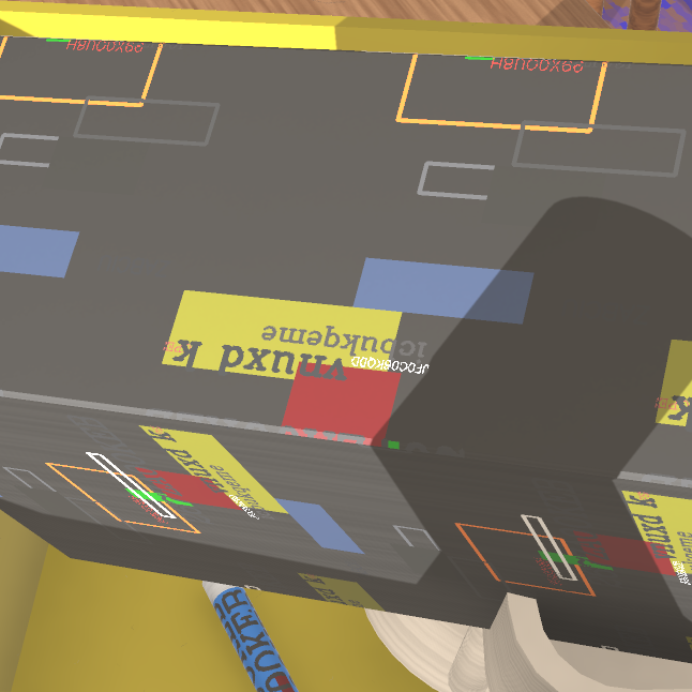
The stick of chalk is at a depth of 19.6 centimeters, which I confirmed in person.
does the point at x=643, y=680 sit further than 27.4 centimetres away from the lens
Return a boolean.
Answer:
True
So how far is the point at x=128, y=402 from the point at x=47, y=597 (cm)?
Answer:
25.2 centimetres or so.
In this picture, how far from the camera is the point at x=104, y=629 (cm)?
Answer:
The point at x=104, y=629 sits about 48.2 centimetres away.
